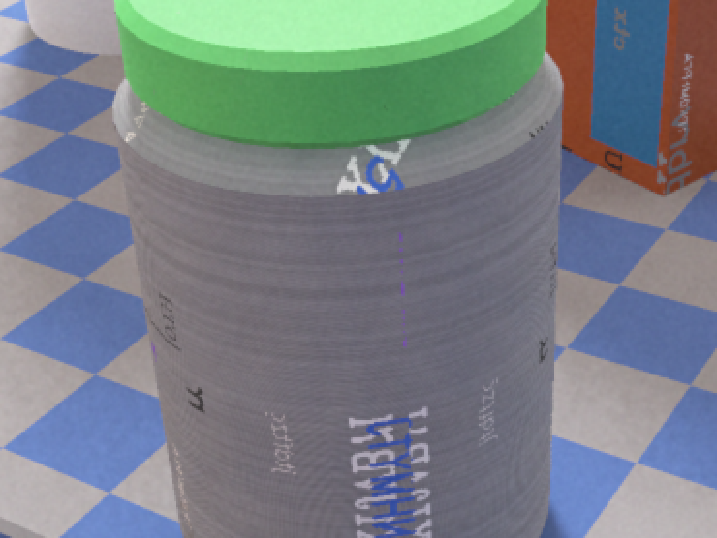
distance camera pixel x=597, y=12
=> Around 376 mm
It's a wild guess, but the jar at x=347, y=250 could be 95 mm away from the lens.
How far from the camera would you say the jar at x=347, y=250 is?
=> Around 206 mm
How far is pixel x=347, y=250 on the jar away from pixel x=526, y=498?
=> Around 71 mm
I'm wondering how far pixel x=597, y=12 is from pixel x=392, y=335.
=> Around 188 mm
